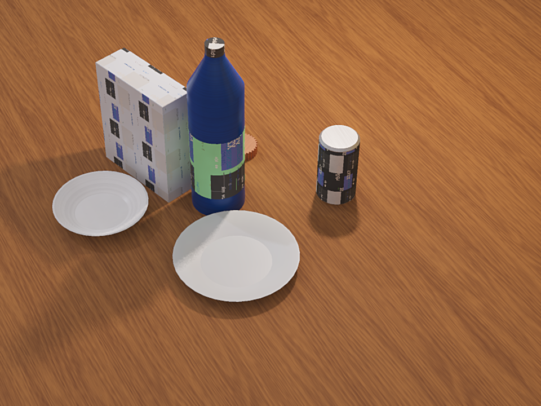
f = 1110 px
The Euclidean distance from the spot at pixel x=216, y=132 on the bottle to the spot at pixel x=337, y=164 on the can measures 21 centimeters.
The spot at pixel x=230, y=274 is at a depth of 170 centimeters.
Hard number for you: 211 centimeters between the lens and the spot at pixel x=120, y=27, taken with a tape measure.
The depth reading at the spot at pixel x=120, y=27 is 211 centimeters.
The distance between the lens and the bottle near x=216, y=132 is 162 centimeters.
